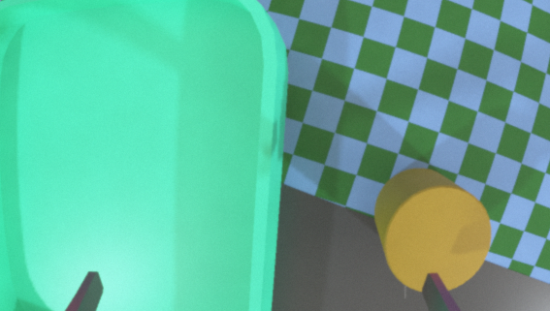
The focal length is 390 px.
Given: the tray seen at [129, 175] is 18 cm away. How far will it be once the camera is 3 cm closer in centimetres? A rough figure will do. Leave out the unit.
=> 15
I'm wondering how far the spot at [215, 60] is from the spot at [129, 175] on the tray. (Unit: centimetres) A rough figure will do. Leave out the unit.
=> 7
